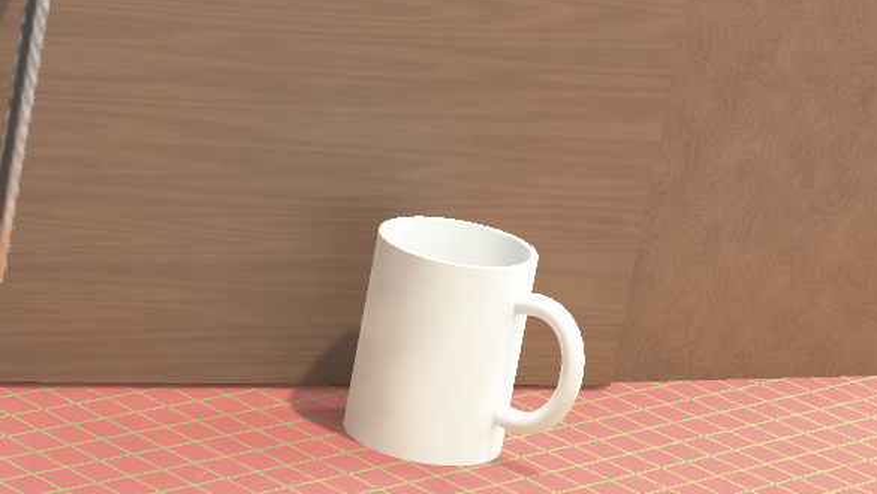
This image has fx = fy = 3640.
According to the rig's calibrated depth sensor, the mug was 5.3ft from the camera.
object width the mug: 0.3ft
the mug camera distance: 5.3ft
